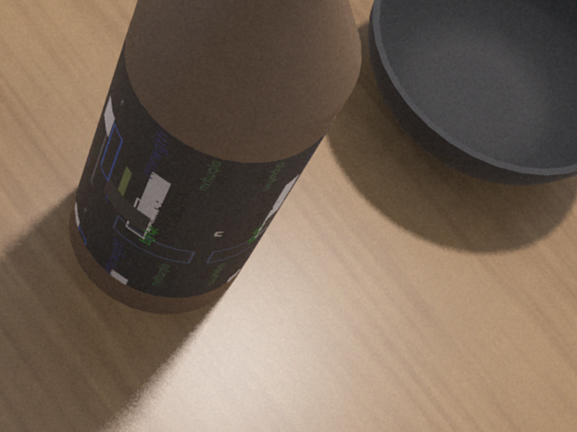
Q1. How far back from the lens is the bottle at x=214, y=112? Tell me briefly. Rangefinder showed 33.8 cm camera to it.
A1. The depth at the bottle at x=214, y=112 is 33.8 cm.

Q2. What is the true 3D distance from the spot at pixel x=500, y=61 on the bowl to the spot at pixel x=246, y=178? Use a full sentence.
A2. The 3D distance between the spot at pixel x=500, y=61 on the bowl and the spot at pixel x=246, y=178 comes to 23.1 cm.

